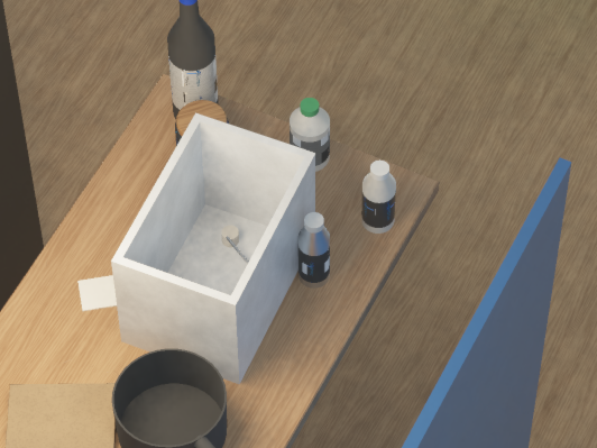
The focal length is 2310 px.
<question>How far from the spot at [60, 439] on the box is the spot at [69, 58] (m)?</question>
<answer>1.67 m</answer>
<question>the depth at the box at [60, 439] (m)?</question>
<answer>3.46 m</answer>
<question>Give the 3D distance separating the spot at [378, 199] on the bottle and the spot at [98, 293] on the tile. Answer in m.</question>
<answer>0.46 m</answer>
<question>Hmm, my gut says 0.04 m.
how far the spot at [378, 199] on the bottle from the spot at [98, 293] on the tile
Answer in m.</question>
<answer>0.46 m</answer>
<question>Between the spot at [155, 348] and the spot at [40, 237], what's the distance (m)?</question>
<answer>1.04 m</answer>
